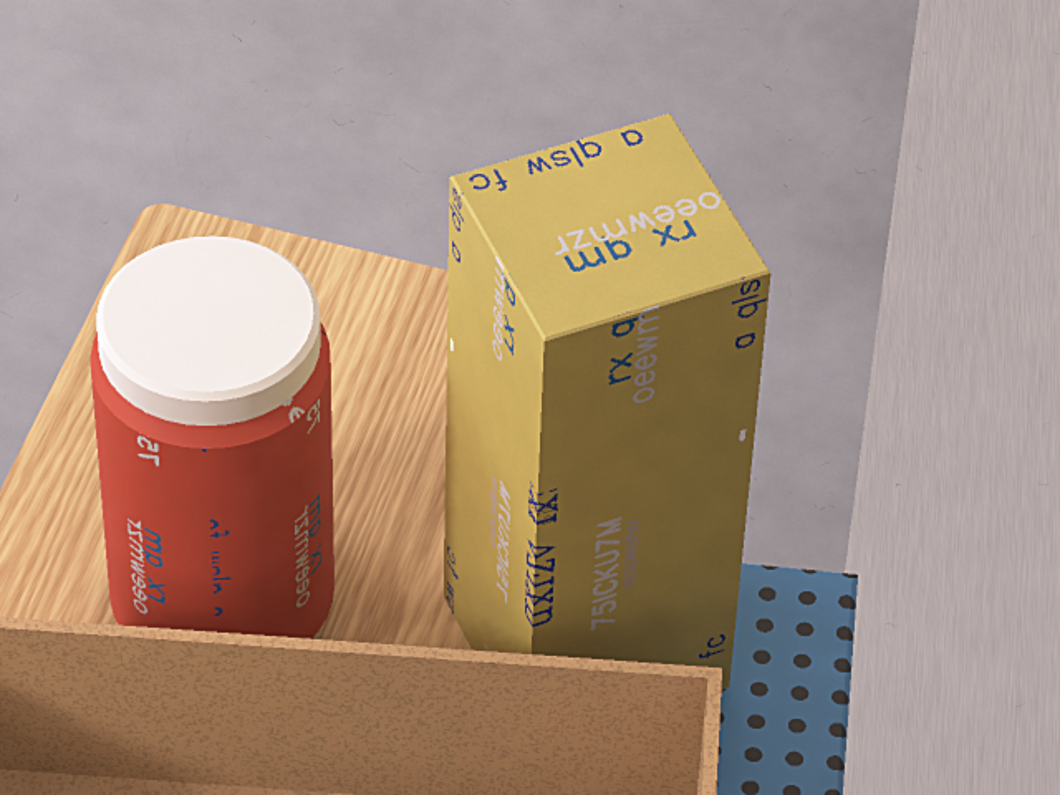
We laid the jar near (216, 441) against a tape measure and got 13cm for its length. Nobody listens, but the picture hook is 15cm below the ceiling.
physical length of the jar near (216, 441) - 13cm
